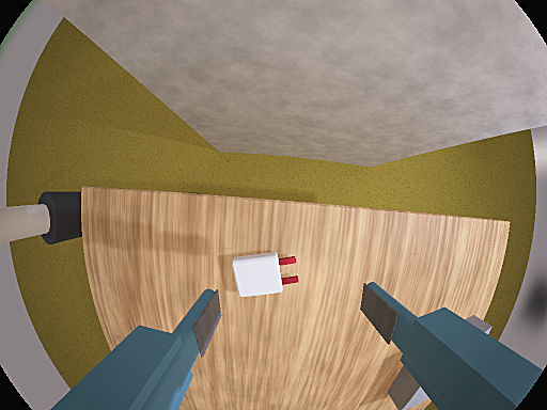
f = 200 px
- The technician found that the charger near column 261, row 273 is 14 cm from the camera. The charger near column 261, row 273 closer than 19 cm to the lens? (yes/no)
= Yes.
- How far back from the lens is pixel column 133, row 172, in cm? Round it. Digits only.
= 76
